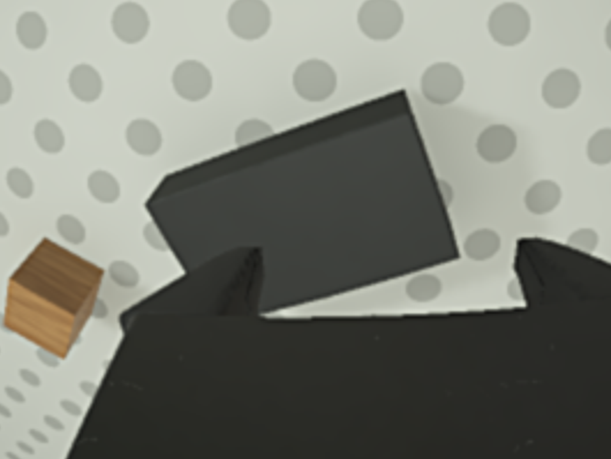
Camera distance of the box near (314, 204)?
7.7 inches
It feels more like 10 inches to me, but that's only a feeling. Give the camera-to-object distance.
7.7 inches
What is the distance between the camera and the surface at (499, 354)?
2.8 inches
